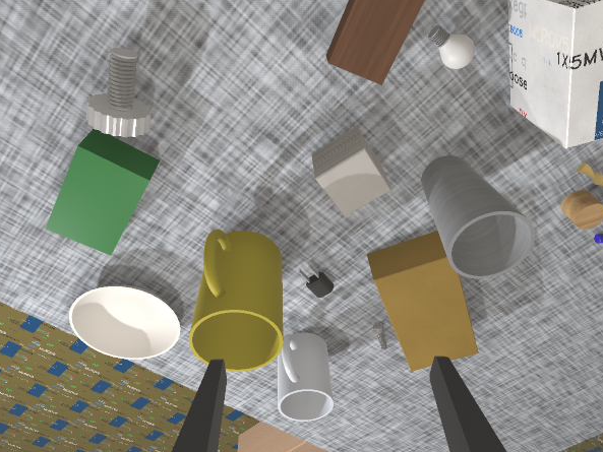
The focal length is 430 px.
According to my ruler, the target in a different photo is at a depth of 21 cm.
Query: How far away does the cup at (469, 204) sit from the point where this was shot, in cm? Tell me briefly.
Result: 33.1 cm, roughly.
